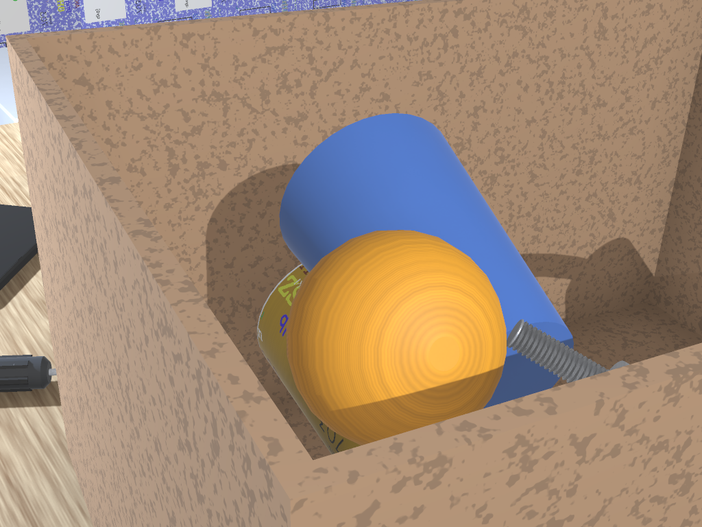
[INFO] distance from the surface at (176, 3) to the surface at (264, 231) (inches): 122.4
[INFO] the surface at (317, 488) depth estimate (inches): 5.8
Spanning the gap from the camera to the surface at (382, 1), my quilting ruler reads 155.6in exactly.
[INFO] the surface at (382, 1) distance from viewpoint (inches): 155.6
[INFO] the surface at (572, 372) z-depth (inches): 10.8
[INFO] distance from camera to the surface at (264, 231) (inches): 18.5
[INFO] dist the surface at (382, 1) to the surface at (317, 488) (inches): 156.8
